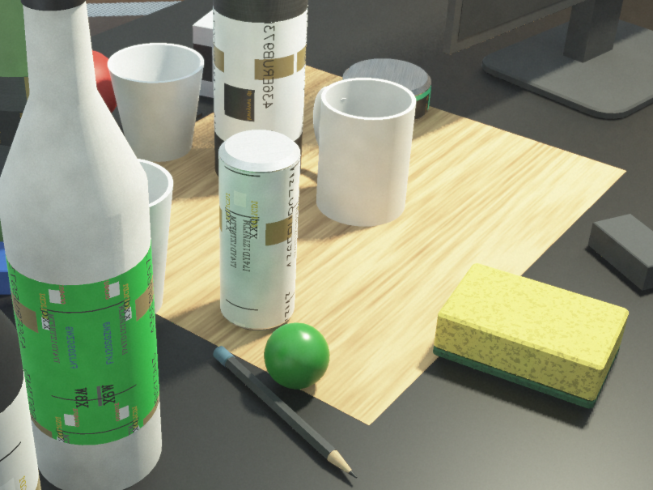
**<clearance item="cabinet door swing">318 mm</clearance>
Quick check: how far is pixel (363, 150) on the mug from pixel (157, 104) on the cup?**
191 mm

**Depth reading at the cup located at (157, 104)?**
883 mm

